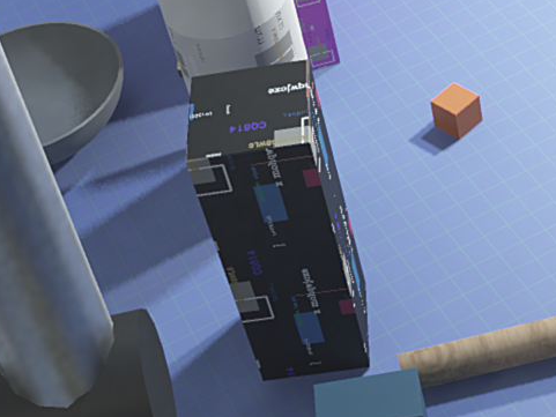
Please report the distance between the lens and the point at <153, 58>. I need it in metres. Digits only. 1.204
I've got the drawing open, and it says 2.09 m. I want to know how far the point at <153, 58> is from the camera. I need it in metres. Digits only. 2.09
